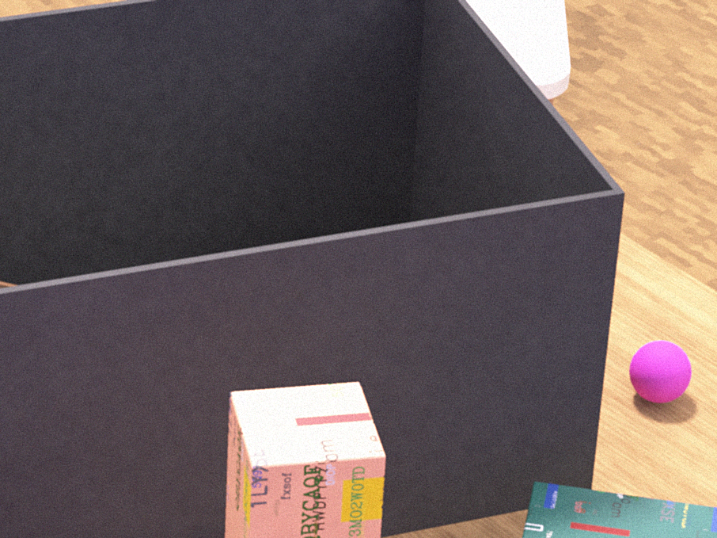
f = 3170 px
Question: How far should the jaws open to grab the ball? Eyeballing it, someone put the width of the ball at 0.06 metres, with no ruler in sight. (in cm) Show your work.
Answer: Depth: about 201.8 cm
Endpoints: (629, 372), (691, 372)
Size in the image = 691 - 629 = 62 px
Physical size = depth * size in the image / focal length = 201.8 * 62 / 3170 = 3.9 cm
